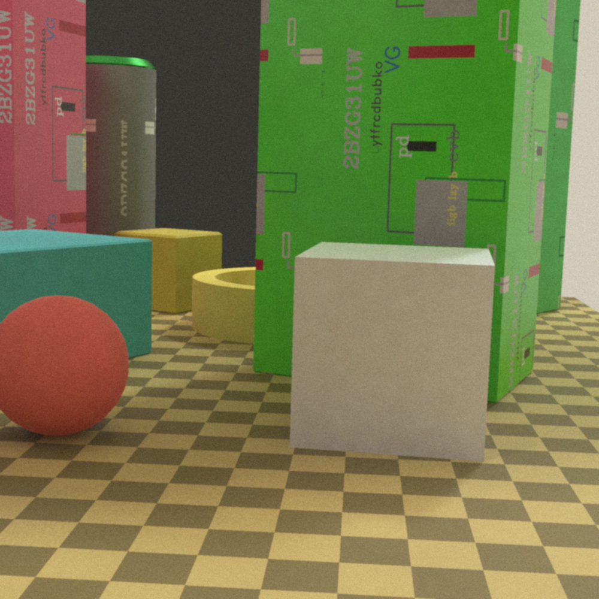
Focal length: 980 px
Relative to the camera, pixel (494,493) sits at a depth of 24.2 centimeters.
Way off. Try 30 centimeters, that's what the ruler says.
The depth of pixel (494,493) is 30 centimeters.
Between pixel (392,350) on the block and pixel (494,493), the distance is 6 centimeters.
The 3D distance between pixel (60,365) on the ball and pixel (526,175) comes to 22 centimeters.
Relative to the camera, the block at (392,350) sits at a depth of 33.2 centimeters.
